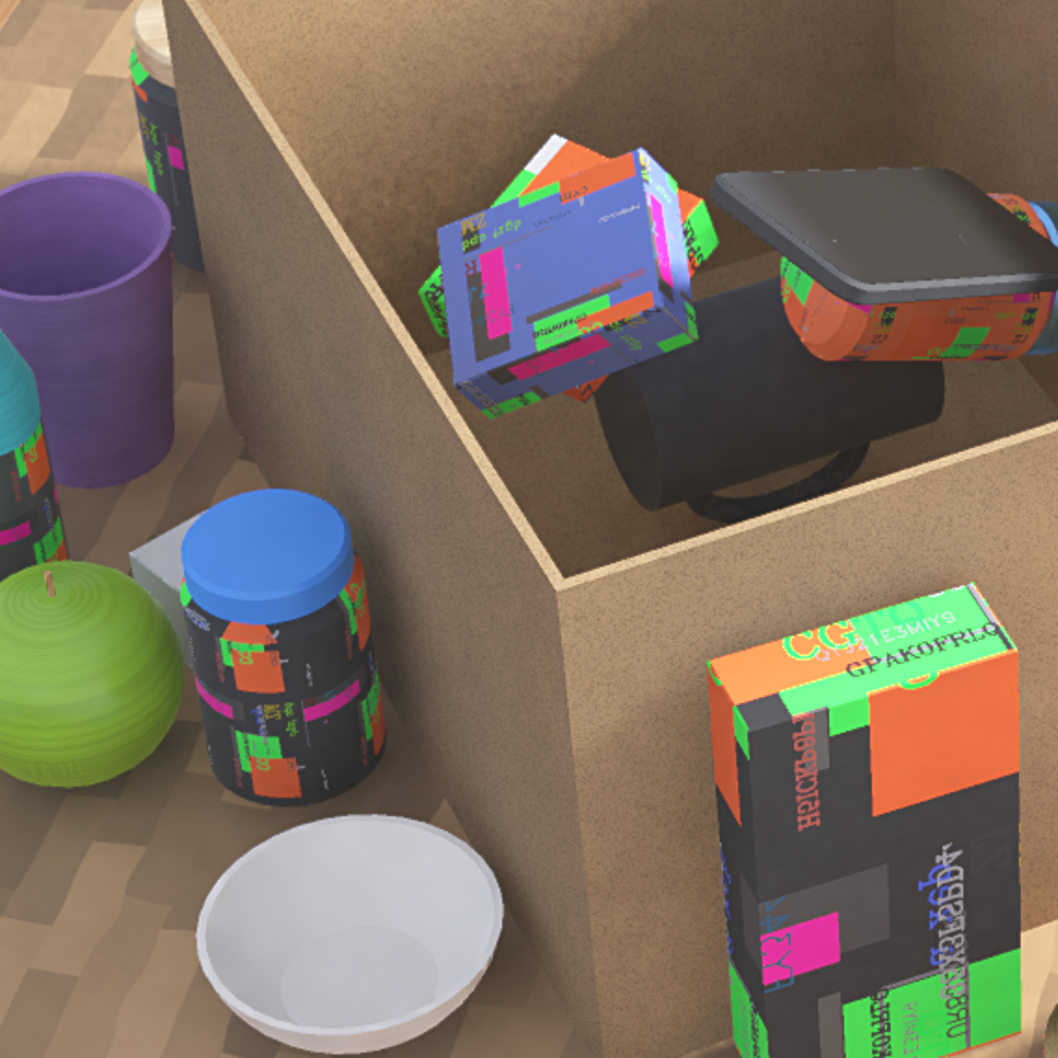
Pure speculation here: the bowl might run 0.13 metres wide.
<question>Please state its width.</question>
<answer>0.1 metres</answer>
